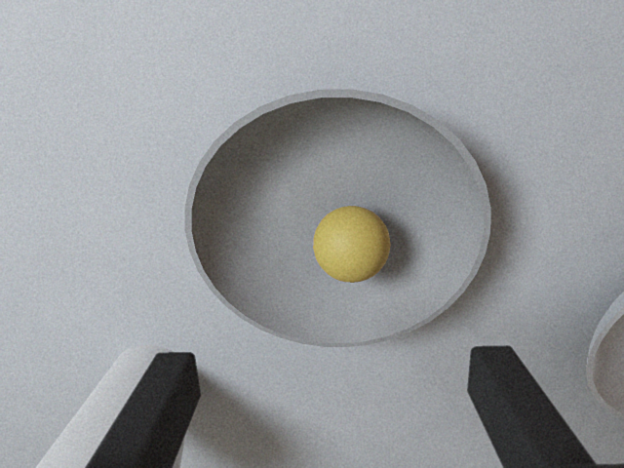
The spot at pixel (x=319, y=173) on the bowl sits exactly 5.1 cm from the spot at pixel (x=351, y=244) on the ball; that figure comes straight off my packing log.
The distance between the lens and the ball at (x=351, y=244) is 23.9 cm.
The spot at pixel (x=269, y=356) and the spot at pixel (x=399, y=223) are 16.1 cm apart.
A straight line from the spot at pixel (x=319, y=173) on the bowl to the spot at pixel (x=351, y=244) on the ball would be 5.1 cm long.
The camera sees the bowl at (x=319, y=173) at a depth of 26.2 cm.
